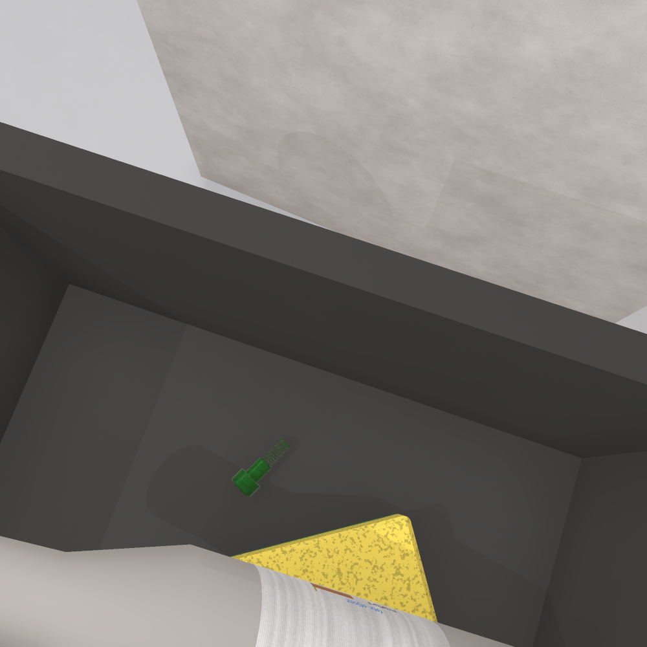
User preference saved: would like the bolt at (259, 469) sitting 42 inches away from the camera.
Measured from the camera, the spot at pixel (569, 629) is 12.2 inches away.
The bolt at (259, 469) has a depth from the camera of 13.9 inches.
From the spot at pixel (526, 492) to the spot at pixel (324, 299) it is 7.3 inches.
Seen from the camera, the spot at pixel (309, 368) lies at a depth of 14.7 inches.
